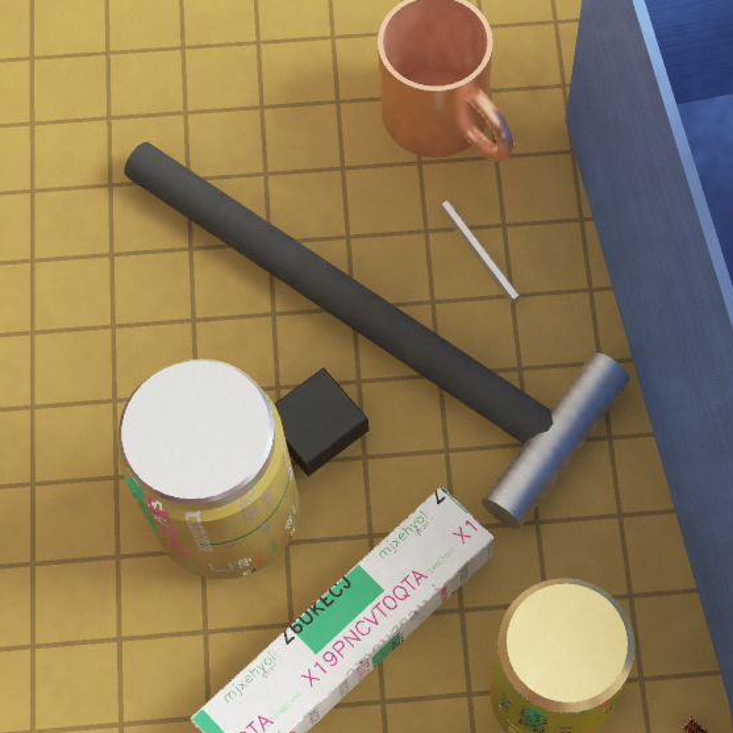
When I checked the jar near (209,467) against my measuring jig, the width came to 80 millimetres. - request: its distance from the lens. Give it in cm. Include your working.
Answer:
True size = 8.0 cm (your figure)
Edges: (130, 489), (287, 449)
Size in pixels = sqrt((287 - 130)^2 + (489 - 449)^2) = 162 px
Focal length: about 1660 px
Depth = focal length * true size / size in pixels = 1660 * 8.0 / 162 = 82.0 cm
